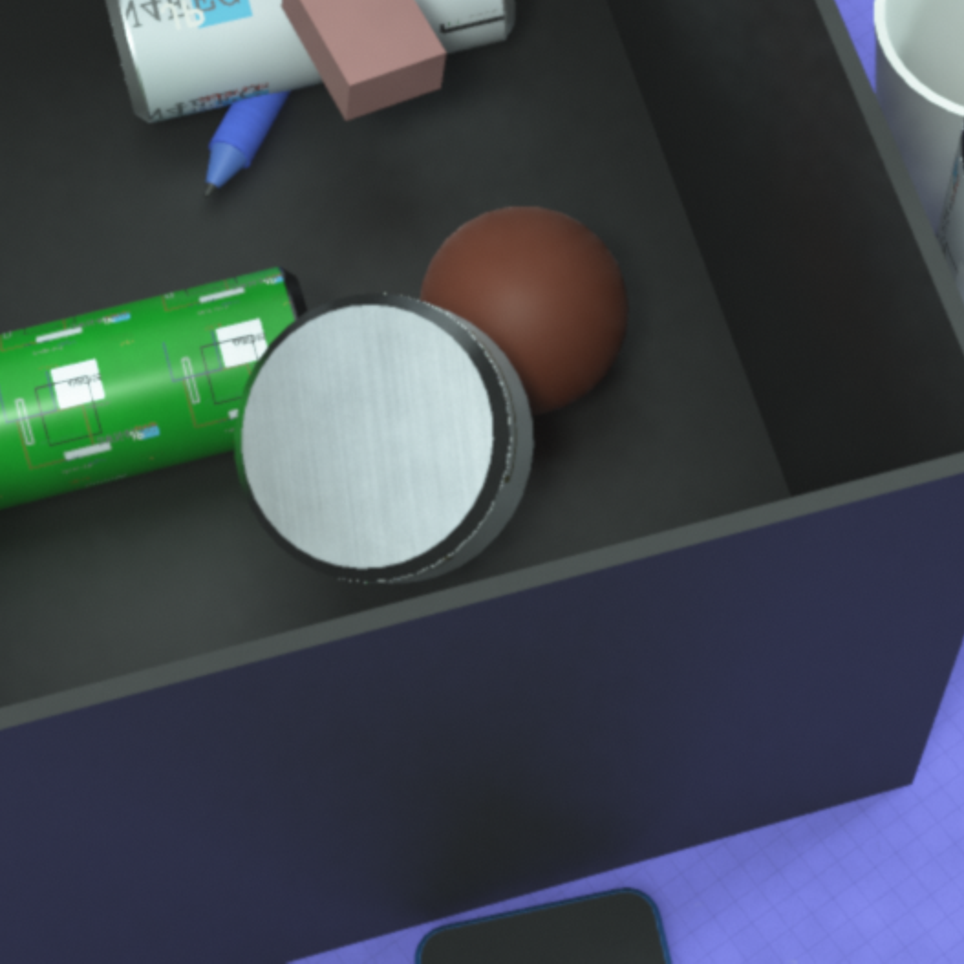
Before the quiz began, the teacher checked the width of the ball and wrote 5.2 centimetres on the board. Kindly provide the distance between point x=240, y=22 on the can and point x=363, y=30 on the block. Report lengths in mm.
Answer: roughly 43 millimetres
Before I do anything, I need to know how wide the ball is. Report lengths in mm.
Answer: 52 millimetres
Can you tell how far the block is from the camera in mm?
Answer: roughly 675 millimetres
